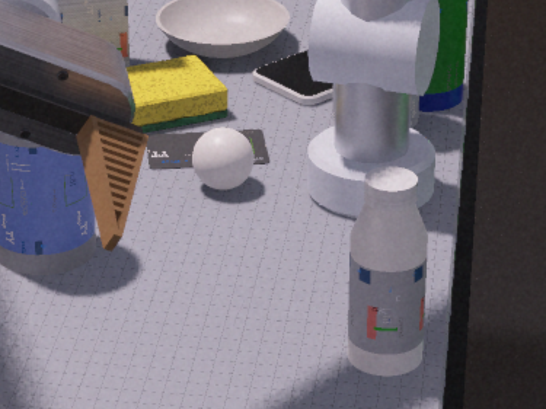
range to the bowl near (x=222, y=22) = 157.8 centimetres.
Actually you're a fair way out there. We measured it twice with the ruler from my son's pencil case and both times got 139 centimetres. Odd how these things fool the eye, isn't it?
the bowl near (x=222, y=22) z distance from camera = 139 centimetres.
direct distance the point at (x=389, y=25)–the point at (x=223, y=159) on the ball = 13.4 centimetres.
